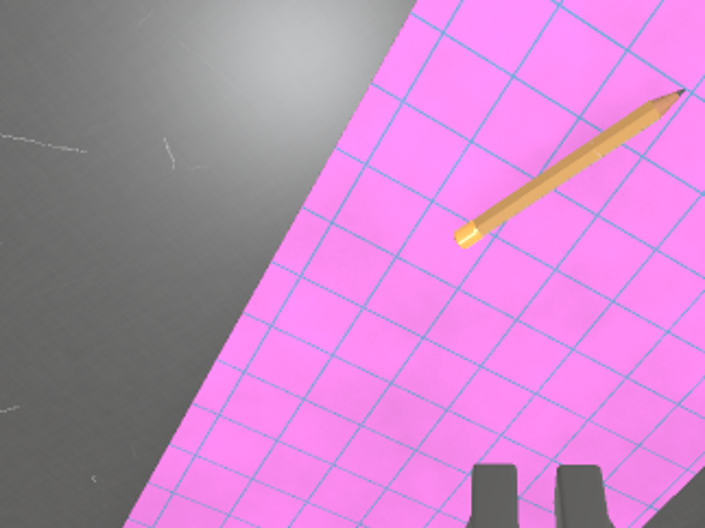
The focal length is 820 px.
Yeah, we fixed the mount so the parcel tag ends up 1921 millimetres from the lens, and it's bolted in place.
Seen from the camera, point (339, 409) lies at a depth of 373 millimetres.
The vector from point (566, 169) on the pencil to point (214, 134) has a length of 131 millimetres.
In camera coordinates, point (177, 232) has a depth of 342 millimetres.
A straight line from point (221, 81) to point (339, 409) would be 152 millimetres long.
